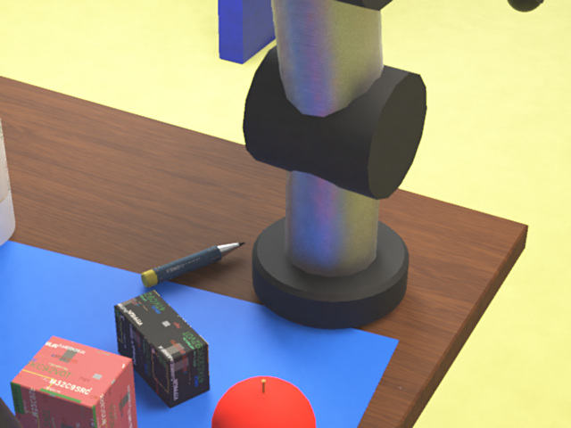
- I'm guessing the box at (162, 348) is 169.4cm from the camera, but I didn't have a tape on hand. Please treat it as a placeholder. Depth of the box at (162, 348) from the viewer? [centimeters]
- About 82.5cm.
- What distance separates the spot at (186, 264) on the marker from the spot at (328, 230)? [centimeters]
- Close to 14.3cm.
